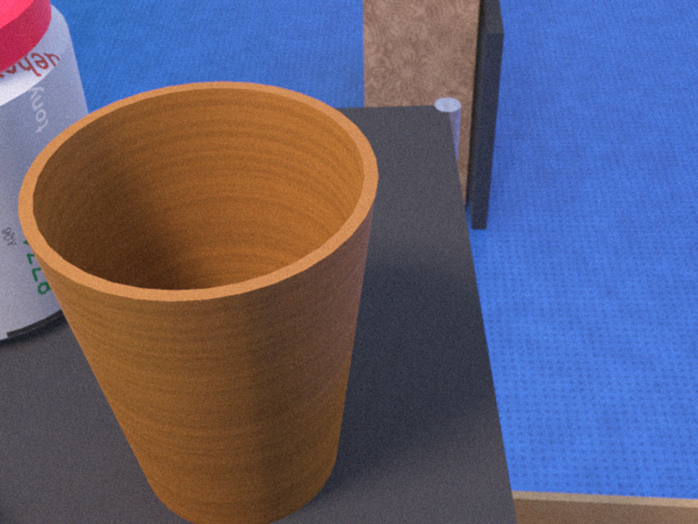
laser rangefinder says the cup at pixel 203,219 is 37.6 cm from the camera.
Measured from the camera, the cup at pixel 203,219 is 37.6 cm away.
